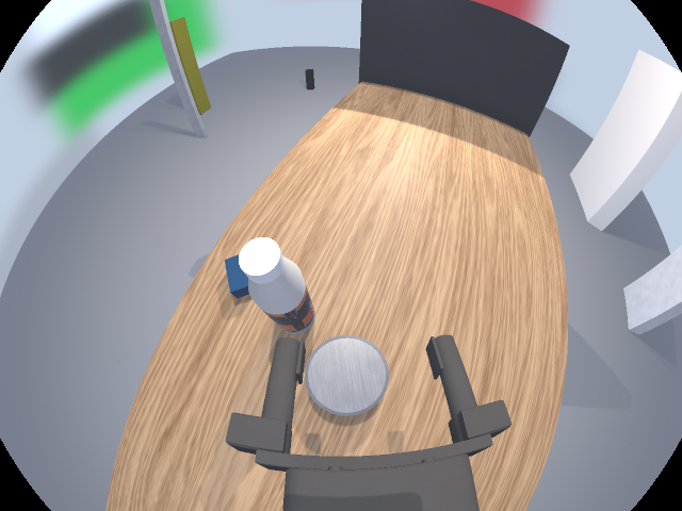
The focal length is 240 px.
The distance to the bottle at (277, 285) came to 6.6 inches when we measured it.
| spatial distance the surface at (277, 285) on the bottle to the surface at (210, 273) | 7.8 inches |
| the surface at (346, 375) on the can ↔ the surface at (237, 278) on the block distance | 6.9 inches |
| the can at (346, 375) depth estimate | 8.4 inches |
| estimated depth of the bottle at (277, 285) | 6.6 inches |
